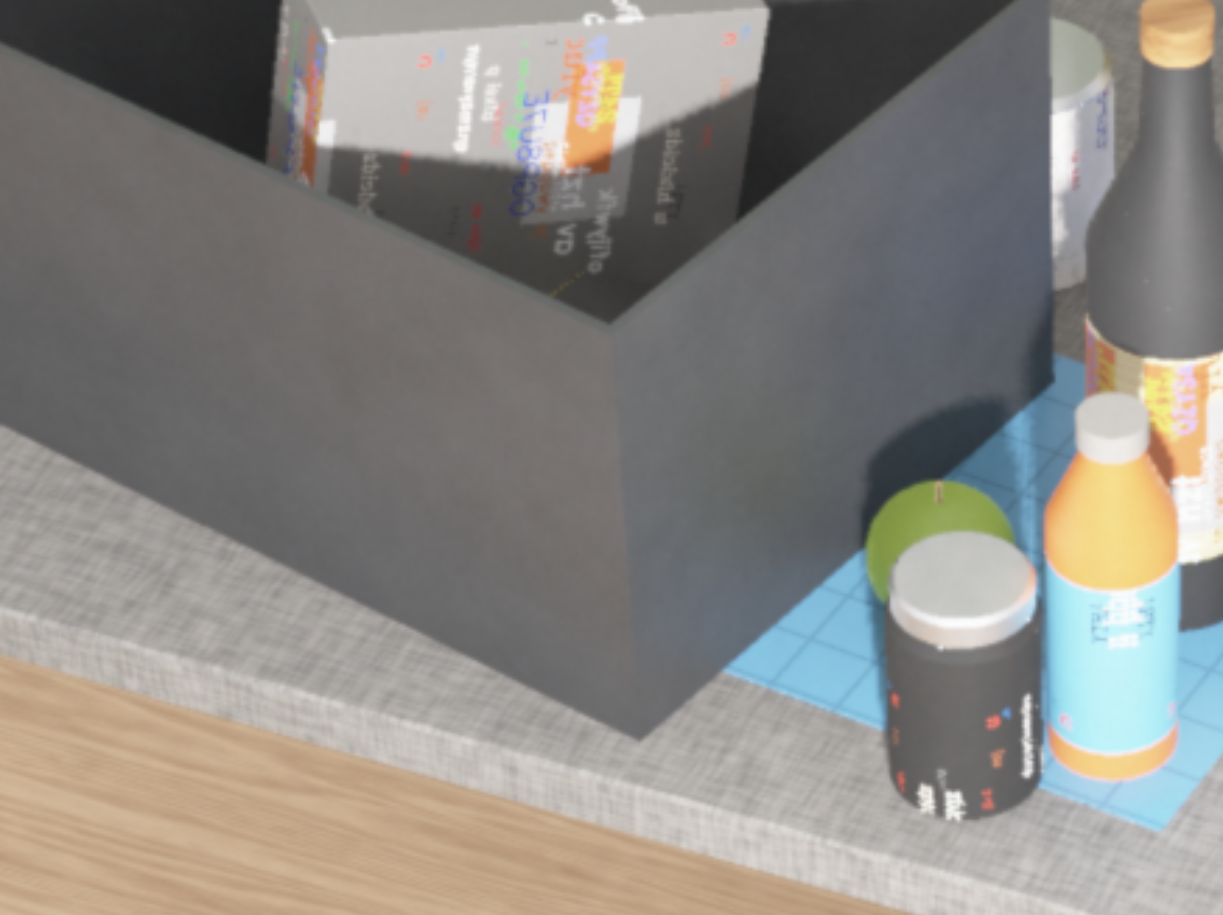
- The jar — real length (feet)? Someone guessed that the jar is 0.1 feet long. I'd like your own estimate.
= 0.4
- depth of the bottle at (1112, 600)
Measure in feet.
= 8.4
